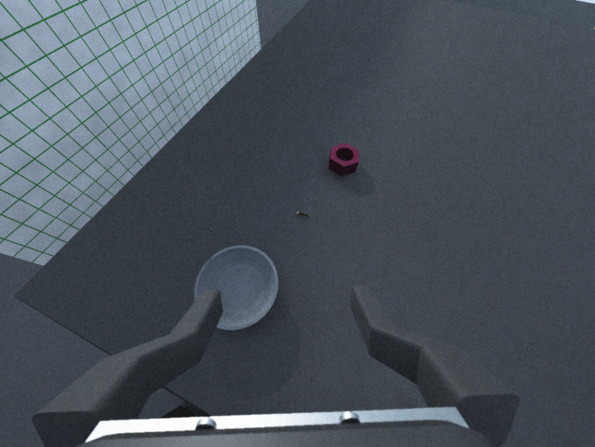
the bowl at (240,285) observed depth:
23.7 cm
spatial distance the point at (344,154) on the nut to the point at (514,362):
29.2 cm
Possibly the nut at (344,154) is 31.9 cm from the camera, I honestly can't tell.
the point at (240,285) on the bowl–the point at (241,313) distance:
2.9 cm
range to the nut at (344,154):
32.1 cm
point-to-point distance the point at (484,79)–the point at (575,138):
17.8 cm
